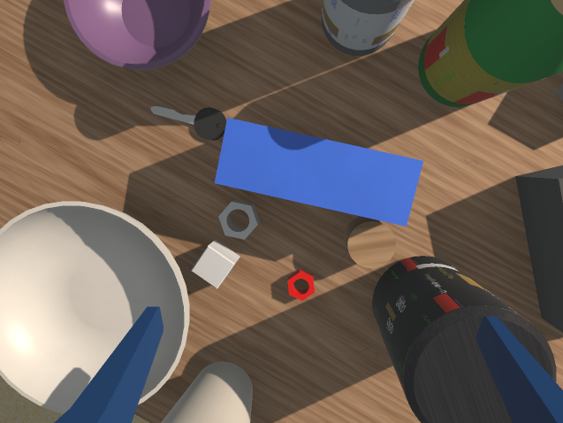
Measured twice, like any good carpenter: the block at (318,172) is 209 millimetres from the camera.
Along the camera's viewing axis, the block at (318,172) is 209 millimetres out.
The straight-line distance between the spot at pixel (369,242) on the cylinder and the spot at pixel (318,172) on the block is 63 millimetres.
